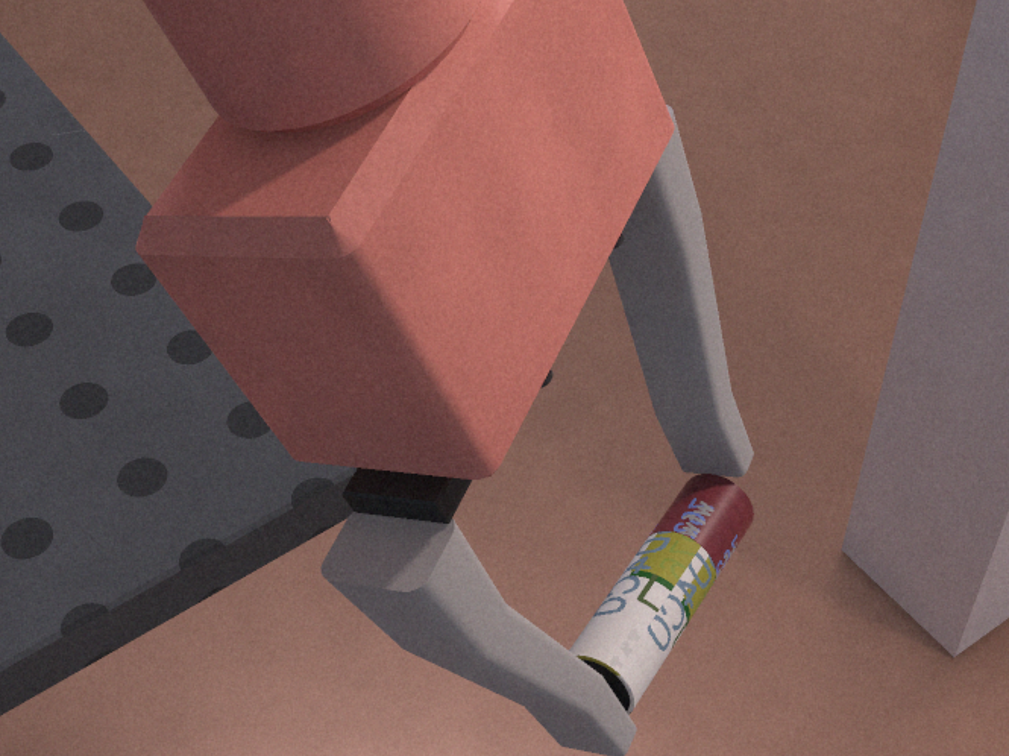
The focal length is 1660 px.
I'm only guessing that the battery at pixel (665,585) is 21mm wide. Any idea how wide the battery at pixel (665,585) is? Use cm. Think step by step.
Distance from the camera: about 36.4 cm
Edges: (630, 564), (695, 608)
Size in pixels = sqrt((695 - 630)^2 + (608 - 564)^2) = 78 px
True size = distance from the camera * size in pixels / focal length = 36.4 * 78 / 1660 = 1.7 cm
